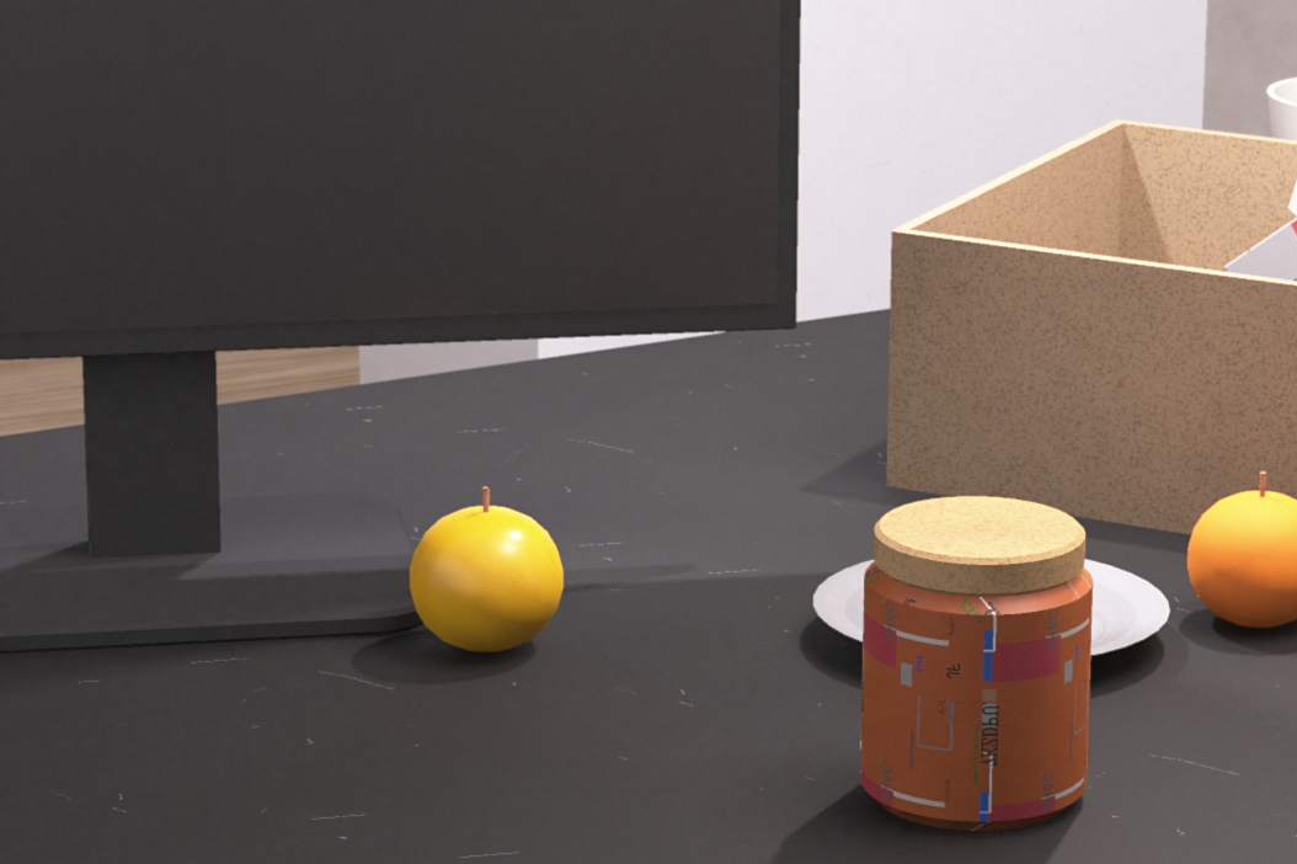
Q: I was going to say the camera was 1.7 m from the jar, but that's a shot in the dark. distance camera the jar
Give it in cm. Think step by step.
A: Real size ≈ 8.3 cm
Edge pixels: (863, 660), (1089, 666)
Size in the image = √((1089 − 863)² + (666 − 660)²) = 226 px
Focal length ≈ 4620 px
Distance = focal length × real size ÷ size in the image = 4620 × 8.3 ÷ 226 = 169.7 cm
